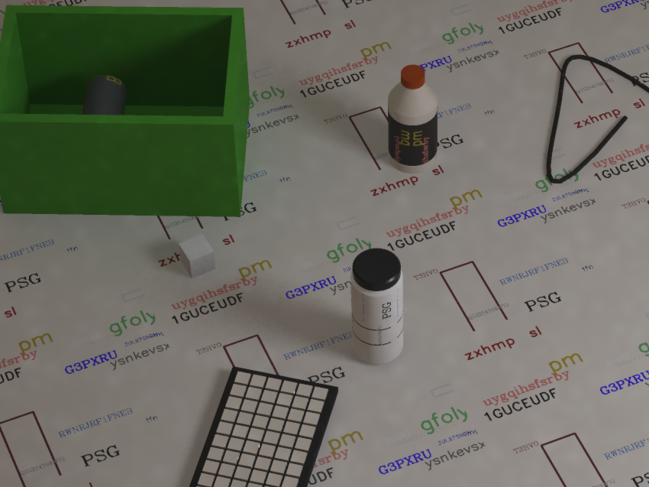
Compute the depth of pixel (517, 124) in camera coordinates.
Approximately 11.2 ft.
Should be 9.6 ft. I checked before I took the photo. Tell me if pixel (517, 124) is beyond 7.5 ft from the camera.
Yes
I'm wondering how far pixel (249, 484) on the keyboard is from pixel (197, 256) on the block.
I get 0.9 ft.
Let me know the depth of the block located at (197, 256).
9.1 ft from the camera.
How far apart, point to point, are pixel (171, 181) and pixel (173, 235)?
Straight line: 0.2 ft.
